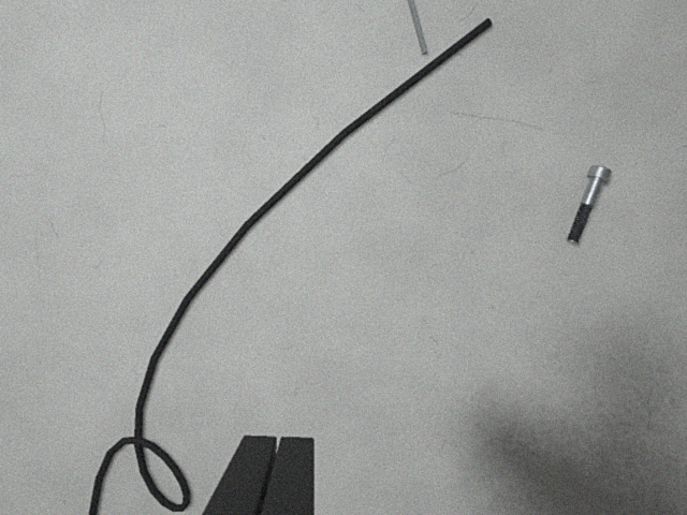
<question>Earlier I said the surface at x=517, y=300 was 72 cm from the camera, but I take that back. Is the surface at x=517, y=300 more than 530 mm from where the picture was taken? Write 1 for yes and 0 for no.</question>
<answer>0</answer>
